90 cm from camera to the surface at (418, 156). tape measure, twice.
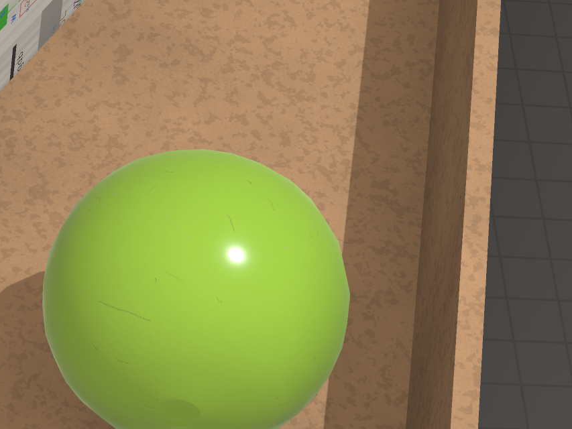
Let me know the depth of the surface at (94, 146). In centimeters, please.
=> 87.7 cm.
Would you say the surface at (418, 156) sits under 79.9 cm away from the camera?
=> No.
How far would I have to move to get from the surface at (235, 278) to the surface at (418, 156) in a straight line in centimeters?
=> 19.1 cm.
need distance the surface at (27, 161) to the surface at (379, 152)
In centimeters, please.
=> 13.5 cm.
